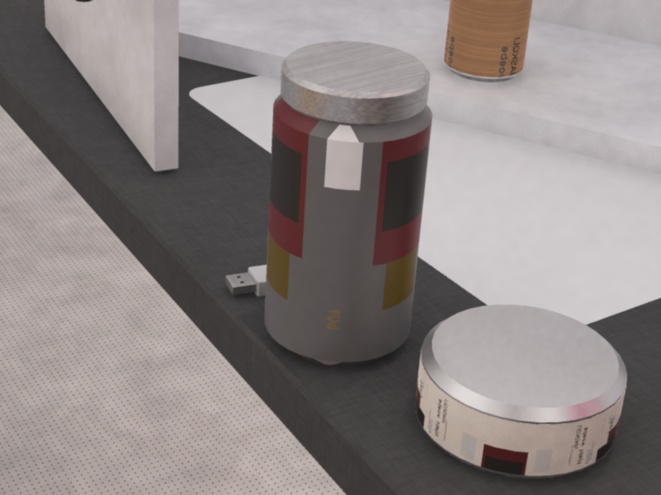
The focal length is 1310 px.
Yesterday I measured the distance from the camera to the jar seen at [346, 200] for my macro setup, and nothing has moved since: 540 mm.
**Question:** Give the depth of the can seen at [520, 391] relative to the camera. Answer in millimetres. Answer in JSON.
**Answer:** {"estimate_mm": 515}

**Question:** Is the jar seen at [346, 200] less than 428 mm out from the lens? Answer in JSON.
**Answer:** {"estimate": false}

